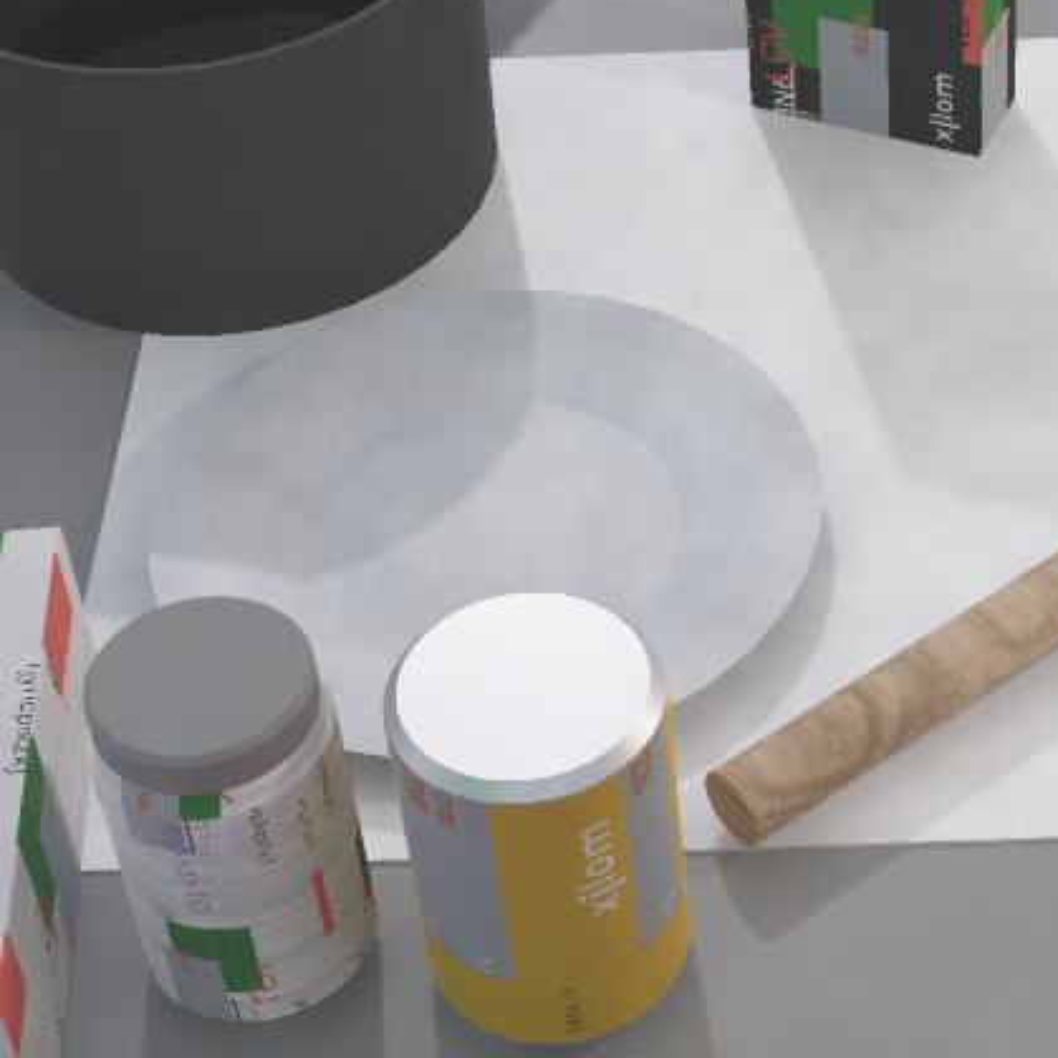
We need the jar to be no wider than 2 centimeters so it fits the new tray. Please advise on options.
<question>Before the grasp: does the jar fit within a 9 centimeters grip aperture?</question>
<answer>Yes</answer>
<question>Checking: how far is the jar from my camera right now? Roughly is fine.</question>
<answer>About 77 centimeters</answer>
